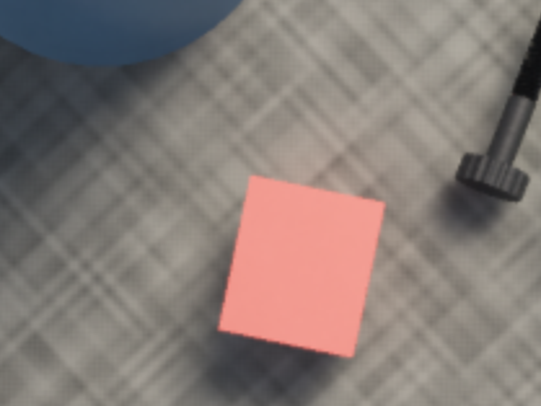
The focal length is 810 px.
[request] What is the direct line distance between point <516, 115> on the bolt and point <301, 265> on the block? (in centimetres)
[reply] Roughly 5.3 cm
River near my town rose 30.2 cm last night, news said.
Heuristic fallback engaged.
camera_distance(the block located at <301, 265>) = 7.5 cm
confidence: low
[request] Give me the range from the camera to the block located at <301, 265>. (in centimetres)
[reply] Roughly 14.9 cm
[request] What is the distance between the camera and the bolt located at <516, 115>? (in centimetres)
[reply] Roughly 15.9 cm
